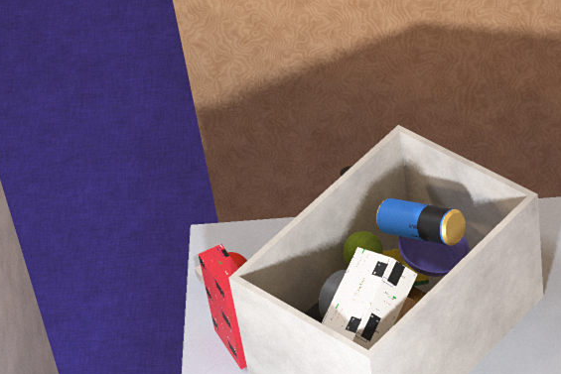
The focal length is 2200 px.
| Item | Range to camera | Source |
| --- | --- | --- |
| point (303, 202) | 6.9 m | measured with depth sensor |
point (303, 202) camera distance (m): 6.9
